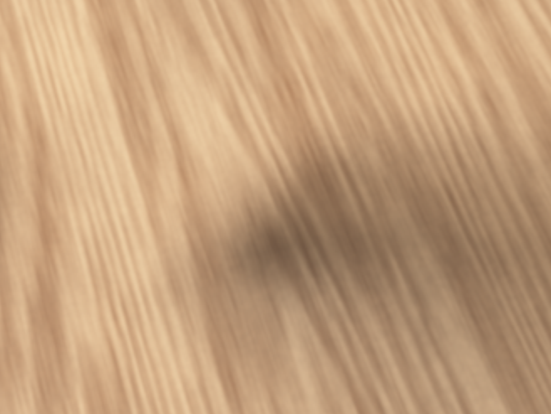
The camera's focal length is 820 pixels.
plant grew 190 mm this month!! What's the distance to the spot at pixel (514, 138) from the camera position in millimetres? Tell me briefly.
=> Somewhere near 115 mm.
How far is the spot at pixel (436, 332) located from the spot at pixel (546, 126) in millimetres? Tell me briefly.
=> Around 34 mm.
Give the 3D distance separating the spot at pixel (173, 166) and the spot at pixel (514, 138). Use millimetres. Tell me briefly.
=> roughly 53 mm
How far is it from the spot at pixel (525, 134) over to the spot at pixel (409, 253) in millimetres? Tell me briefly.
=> 24 mm
